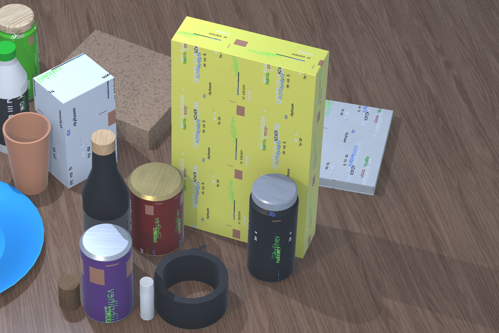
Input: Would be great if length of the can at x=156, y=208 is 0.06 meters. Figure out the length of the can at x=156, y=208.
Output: 0.13 meters
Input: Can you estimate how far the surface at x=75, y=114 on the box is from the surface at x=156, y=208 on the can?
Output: 0.19 meters
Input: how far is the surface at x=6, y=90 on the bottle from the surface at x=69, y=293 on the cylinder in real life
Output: 0.33 meters
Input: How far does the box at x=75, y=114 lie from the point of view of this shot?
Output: 2.21 meters
